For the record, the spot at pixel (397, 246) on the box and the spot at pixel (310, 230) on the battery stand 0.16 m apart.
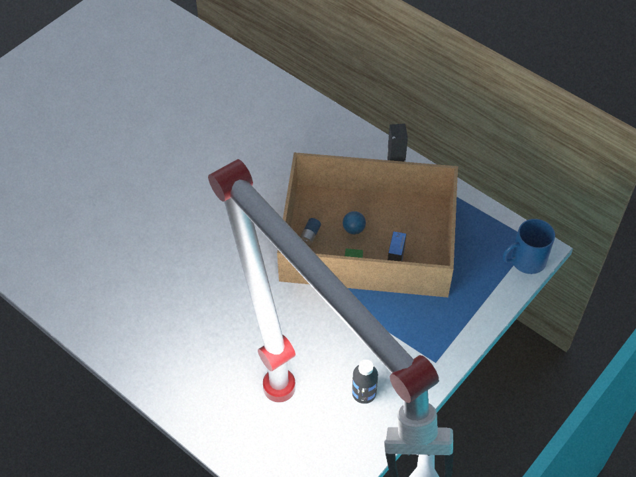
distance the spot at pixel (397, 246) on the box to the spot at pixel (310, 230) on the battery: 0.16 m.
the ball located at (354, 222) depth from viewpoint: 1.78 m.
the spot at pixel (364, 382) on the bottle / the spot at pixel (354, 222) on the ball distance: 0.33 m.
